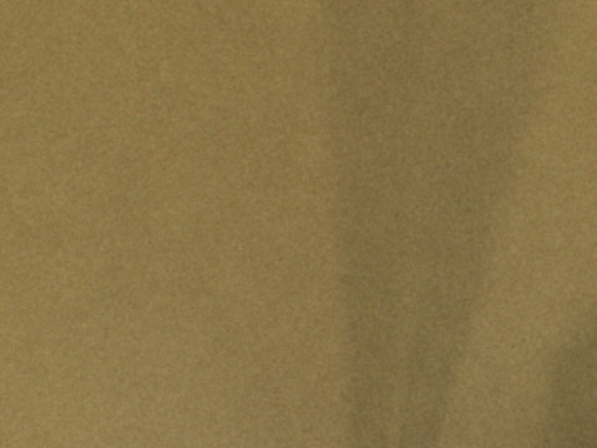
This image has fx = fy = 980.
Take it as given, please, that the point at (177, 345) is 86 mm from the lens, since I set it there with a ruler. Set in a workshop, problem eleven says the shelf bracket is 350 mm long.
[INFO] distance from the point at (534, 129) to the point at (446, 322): 18 mm
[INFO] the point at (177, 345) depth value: 86 mm
